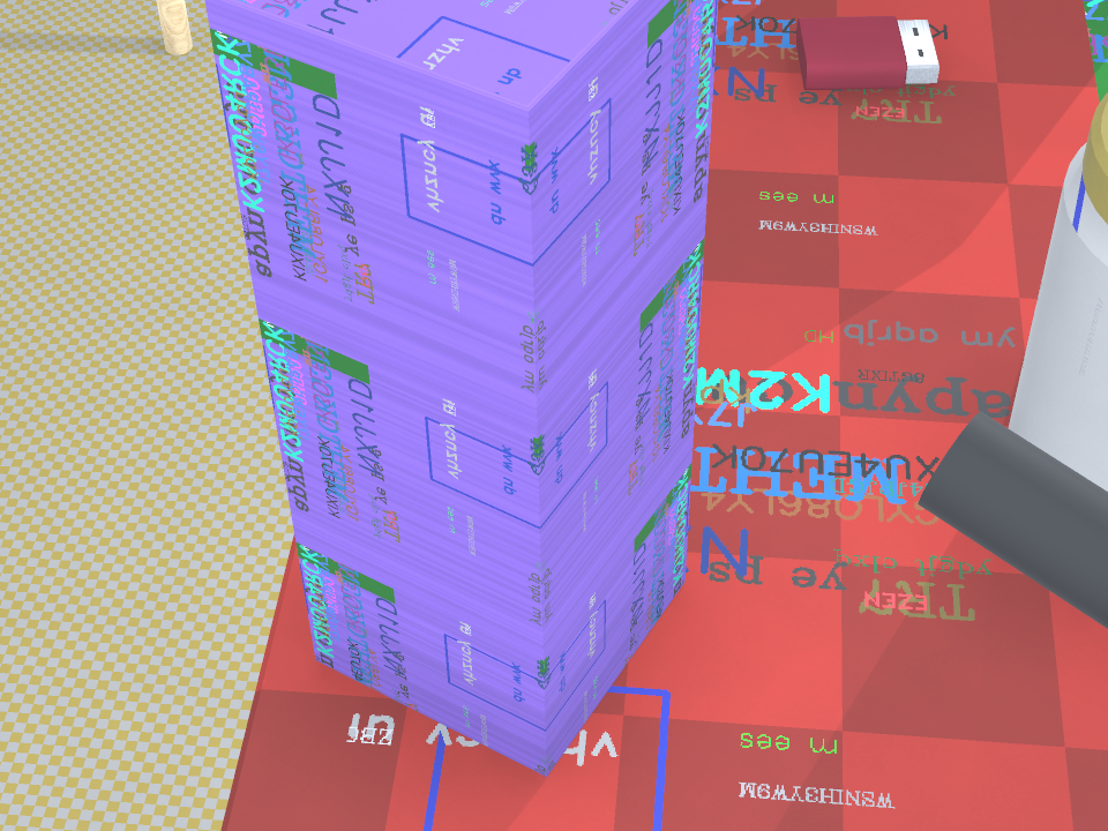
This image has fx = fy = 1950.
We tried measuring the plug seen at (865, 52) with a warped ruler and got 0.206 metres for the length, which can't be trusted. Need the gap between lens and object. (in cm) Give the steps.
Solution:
Physical size: about 4.8 cm
Opposite edges: (798, 54), (935, 51)
Size in the image = sqrt((935 - 798)^2 + (54 - 51)^2) = 137 px
Depth = focal length * physical size / size in the image = 1950 * 4.8 / 137 = 68.3 cm
